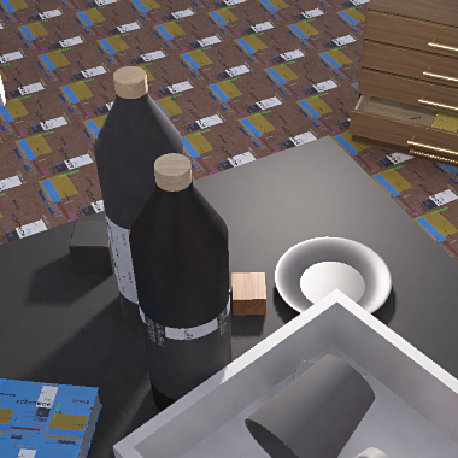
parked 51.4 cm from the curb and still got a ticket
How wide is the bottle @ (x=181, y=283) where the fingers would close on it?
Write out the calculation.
Distance ≈ 73.7 cm
Endpoints: (137, 286), (227, 273)
Span in pixels = √((227 − 137)² + (286 − 273)²) = 91 px
Focal length ≈ 820 px
Real span = distance × span in pixels ÷ focal length = 73.7 × 91 ÷ 820 = 8.2 cm
